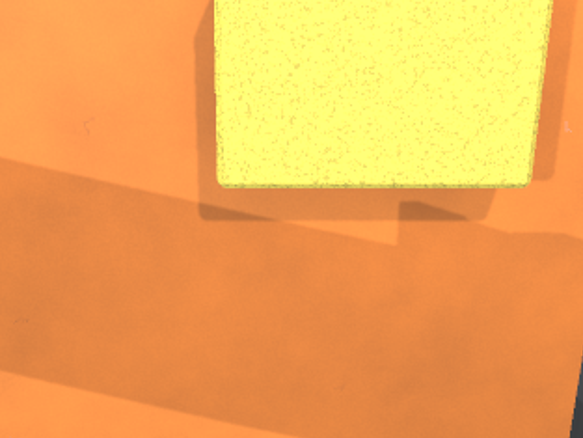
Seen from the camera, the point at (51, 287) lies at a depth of 258mm.
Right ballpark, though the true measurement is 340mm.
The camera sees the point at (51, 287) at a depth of 340mm.
